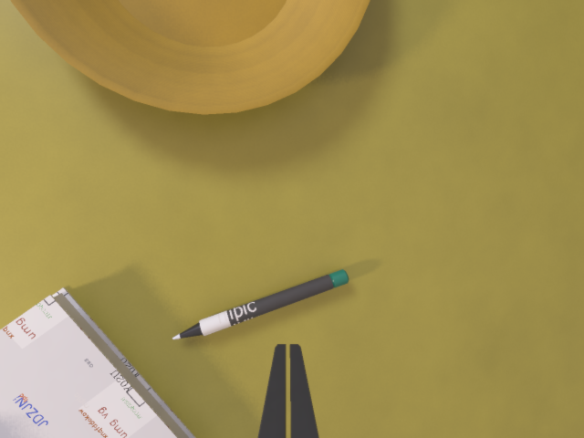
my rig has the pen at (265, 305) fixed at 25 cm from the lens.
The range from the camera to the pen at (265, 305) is 25 cm.
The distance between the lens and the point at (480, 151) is 28.8 cm.
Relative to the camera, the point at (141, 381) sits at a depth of 24.6 cm.
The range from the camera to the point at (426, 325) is 28.9 cm.
